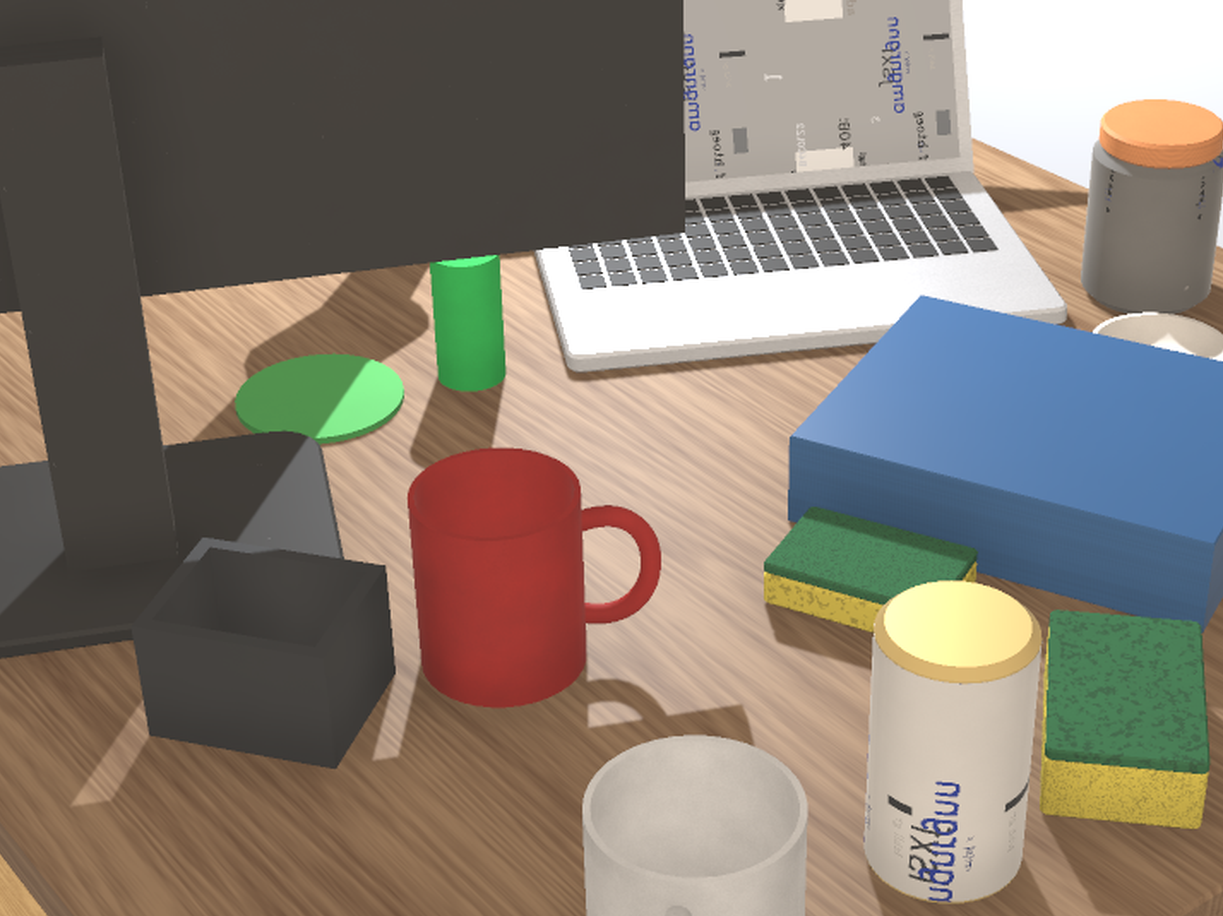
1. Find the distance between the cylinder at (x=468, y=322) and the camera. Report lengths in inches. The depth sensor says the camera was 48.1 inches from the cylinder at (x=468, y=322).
48.1 inches.
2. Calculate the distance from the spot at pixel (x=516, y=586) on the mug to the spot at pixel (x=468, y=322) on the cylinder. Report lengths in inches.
11.1 inches.
